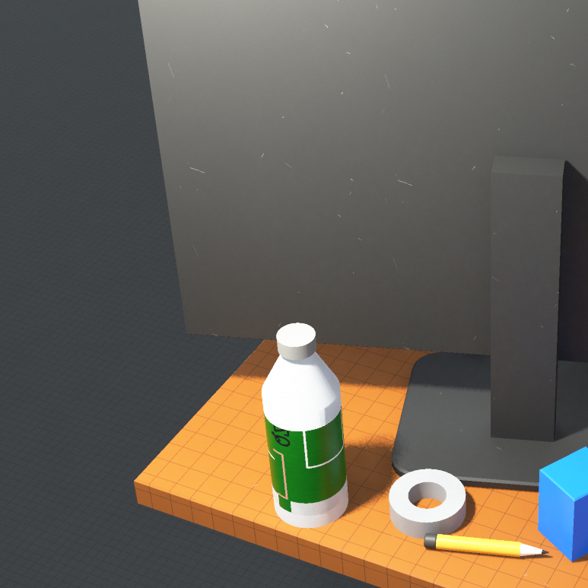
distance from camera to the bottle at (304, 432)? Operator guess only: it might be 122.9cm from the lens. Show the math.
Real size: about 6.1 cm
Edges: (265, 429), (342, 421)
Size in pixels = sqrt((342 - 265)^2 + (429 - 421)^2) = 77 px
Focal length: about 1540 px
Depth = focal length * real size / size in pixels = 1540 * 6.1 / 77 = 122.0 cm
